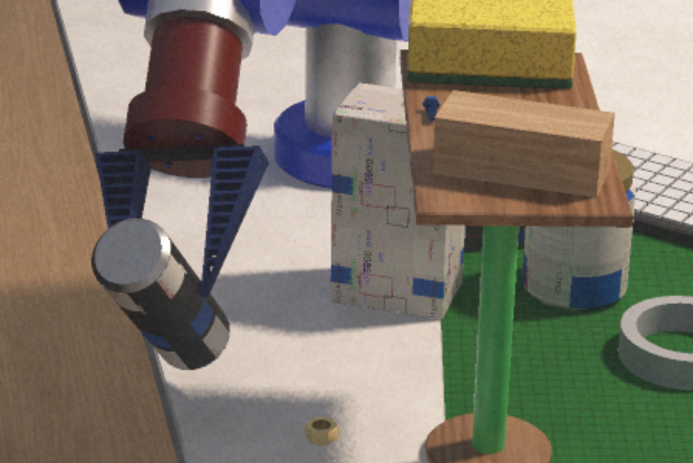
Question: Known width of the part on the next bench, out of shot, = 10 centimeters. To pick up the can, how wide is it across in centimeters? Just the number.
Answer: 5.1

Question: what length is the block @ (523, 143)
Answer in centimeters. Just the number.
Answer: 10.1

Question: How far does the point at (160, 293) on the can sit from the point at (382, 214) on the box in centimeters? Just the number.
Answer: 24.4

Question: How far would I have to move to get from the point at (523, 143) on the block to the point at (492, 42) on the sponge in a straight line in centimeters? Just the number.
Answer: 14.9

